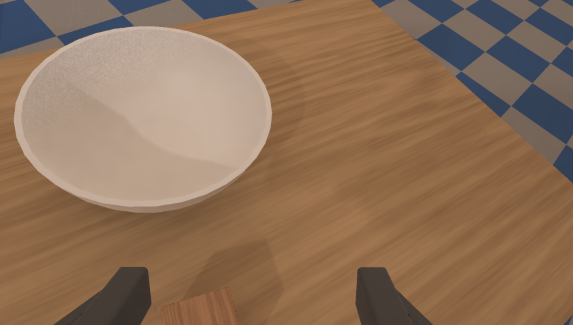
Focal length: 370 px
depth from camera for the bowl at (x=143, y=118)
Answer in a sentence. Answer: I'd estimate 24.7 cm.
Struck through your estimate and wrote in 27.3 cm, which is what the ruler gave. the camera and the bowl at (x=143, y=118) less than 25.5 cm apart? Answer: No.
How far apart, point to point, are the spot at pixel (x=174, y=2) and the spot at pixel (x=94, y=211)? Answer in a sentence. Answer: It comes to 23.5 cm.
